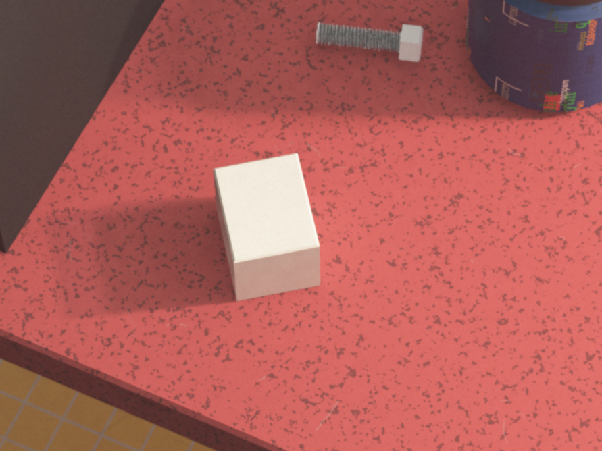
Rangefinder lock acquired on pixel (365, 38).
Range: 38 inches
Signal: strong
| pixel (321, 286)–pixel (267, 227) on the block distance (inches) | 1.5 |
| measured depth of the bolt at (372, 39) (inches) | 38 |
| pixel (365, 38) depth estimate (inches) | 38 |
